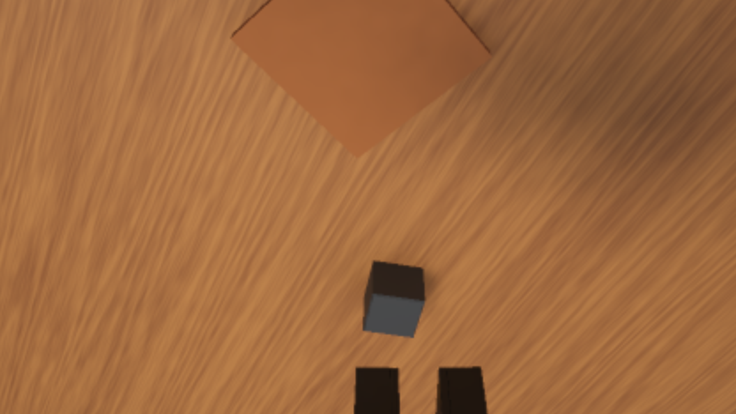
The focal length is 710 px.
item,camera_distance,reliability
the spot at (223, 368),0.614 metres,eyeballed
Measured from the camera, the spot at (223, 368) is 0.468 metres away.
